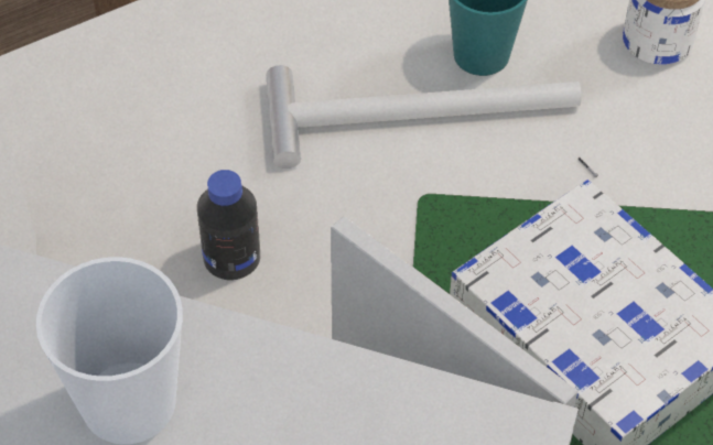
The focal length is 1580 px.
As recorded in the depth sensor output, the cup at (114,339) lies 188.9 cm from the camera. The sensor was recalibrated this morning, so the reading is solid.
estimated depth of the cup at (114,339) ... 188.9 cm
